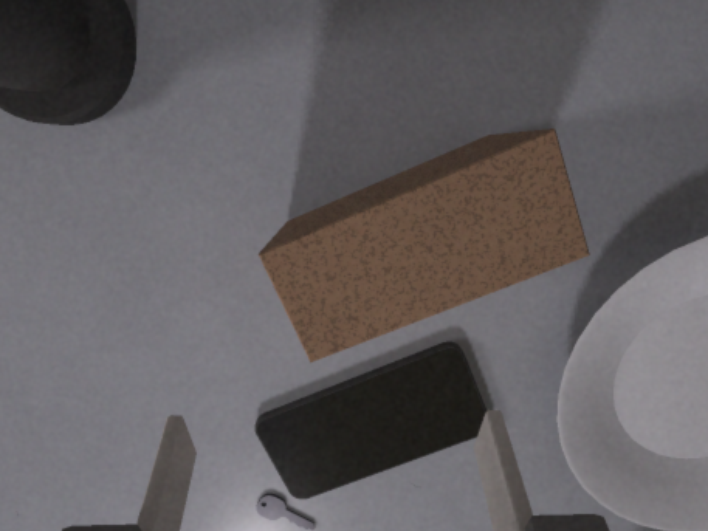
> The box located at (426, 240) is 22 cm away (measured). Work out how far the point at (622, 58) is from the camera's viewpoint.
It's 30.5 cm away.
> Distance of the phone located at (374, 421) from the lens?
35 cm from the camera.
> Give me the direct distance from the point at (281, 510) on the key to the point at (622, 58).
It comes to 39.4 cm.
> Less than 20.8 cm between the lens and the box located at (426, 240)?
no
